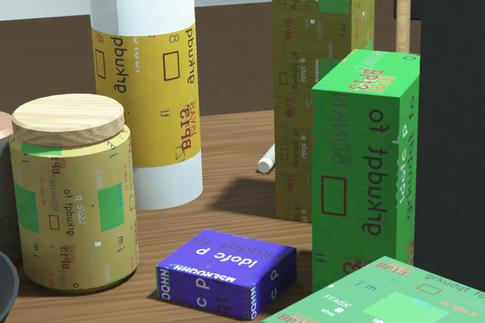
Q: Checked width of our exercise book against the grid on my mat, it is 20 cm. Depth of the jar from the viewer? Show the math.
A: True span ≈ 8.6 cm
Endpoints: (16, 198), (133, 188)
Span in the image = √((133 − 16)² + (198 − 188)²) = 117 px
Focal length ≈ 1160 px
Depth = focal length × true span / span in the image = 1160 × 8.6 / 117 = 85.3 cm
